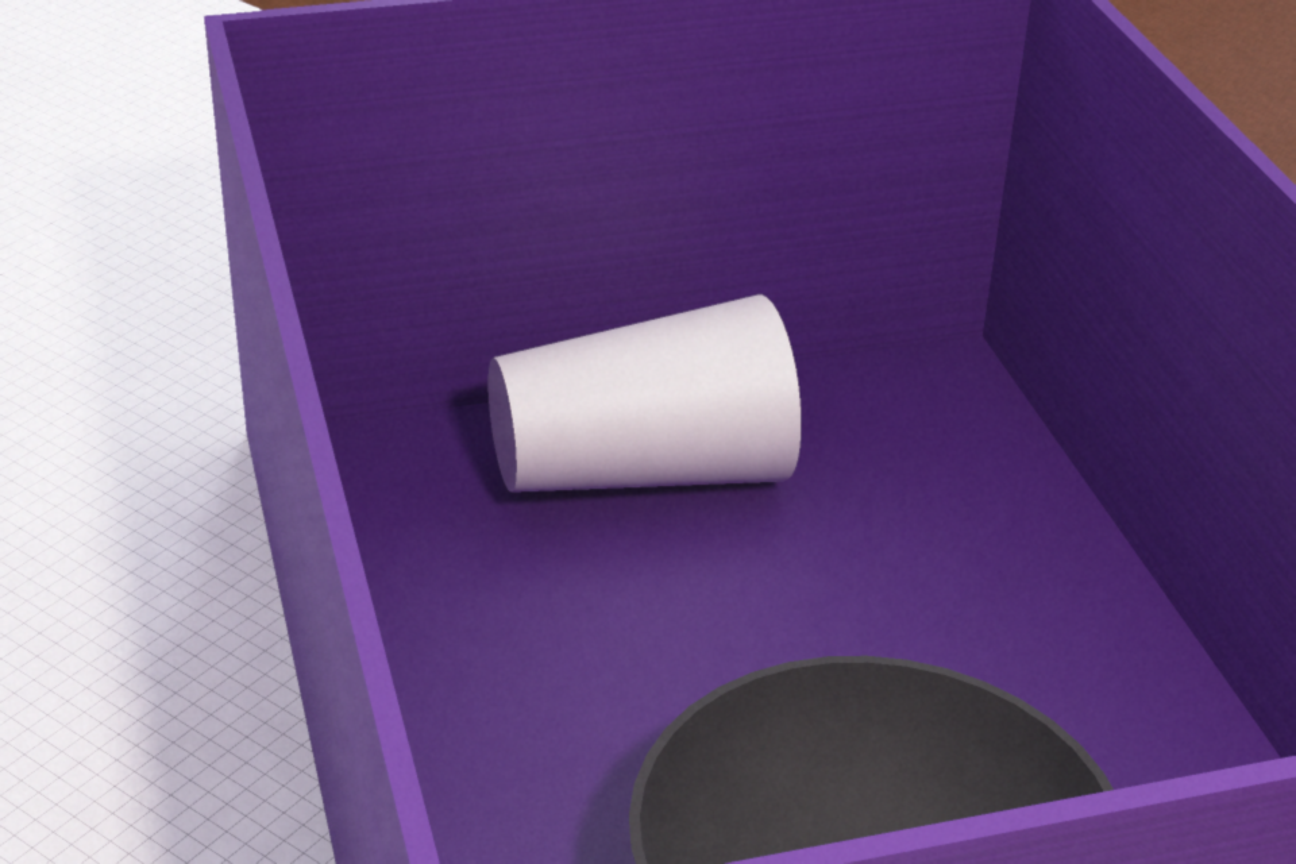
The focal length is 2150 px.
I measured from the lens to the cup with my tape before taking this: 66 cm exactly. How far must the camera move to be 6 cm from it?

It works out to 60 cm.

